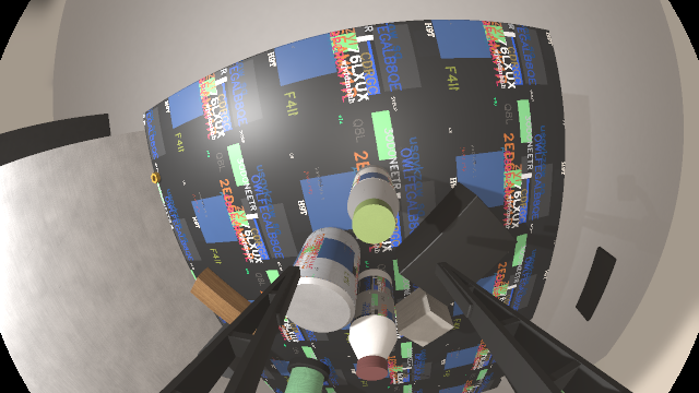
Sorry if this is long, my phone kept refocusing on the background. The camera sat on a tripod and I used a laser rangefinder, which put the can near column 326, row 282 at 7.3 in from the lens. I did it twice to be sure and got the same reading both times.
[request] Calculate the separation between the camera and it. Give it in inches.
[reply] 7.3
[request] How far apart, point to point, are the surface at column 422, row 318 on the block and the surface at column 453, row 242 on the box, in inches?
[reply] 4.4
